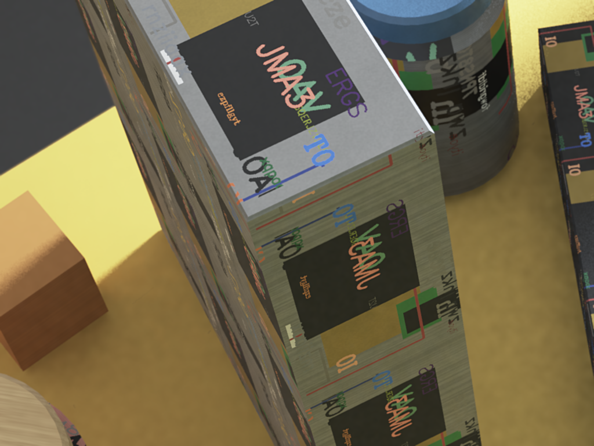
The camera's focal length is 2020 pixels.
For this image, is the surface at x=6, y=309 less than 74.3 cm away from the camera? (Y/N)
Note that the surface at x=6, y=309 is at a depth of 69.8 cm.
Y.
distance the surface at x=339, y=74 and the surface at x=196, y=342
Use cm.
28.1
